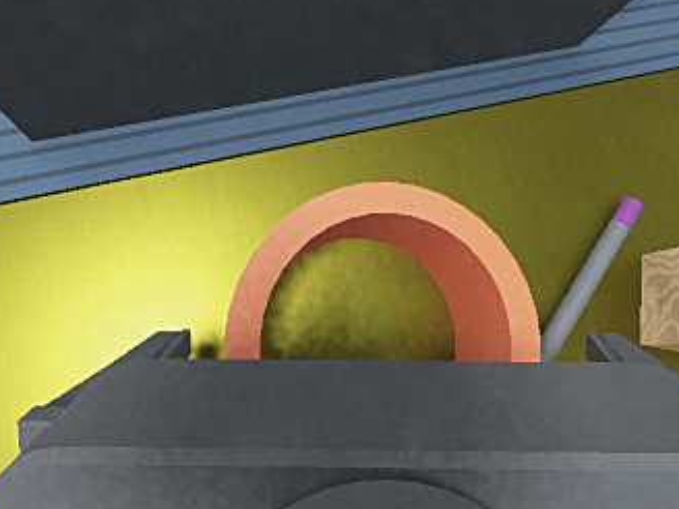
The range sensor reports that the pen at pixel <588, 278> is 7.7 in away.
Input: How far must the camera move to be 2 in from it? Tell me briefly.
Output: That comes to 5.7 in.
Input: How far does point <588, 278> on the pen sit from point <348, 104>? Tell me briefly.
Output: Straight line: 25.5 in.
